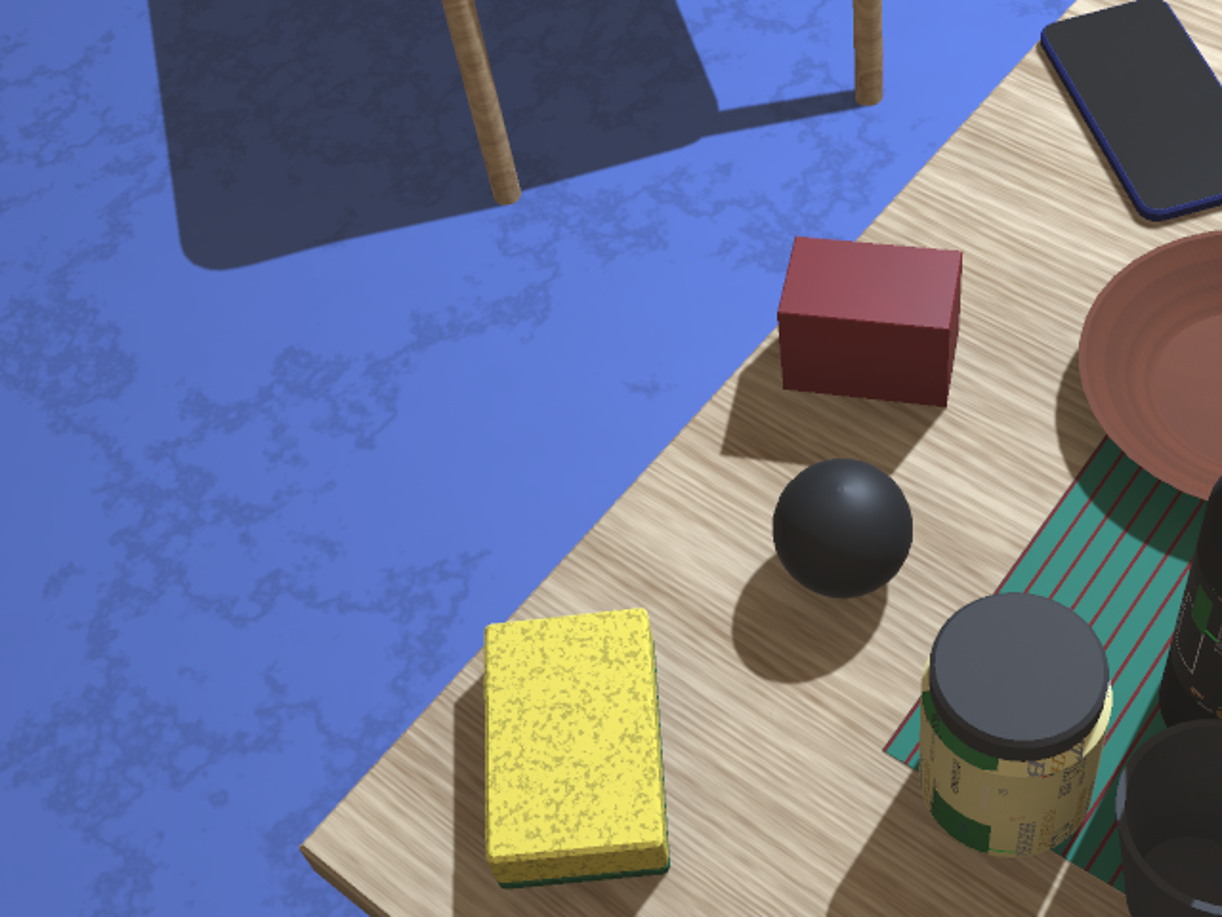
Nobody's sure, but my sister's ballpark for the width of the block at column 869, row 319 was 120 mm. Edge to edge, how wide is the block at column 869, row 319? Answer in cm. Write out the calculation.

Distance ≈ 79.1 cm
Endpoints: (777, 313), (958, 329)
Apparent size = √((958 - 777)² + (329 - 313)²) = 182 px
Focal length ≈ 1770 px
Physical size = distance × apparent size / focal length = 79.1 × 182 / 1770 = 8.1 cm
